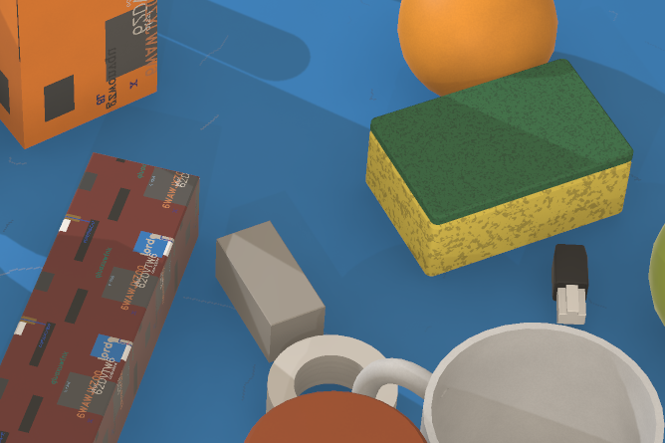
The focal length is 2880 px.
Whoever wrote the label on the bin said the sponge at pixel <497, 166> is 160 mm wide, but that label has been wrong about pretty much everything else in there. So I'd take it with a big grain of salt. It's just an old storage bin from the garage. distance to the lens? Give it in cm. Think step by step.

Physical span ≈ 7.3 cm
Endpoints: (473, 86), (525, 244)
Span in the image = √((525 − 473)² + (244 − 86)²) = 166 px
Distance = focal length × physical span ÷ span in the image = 2880 × 7.3 ÷ 166 = 126.7 cm
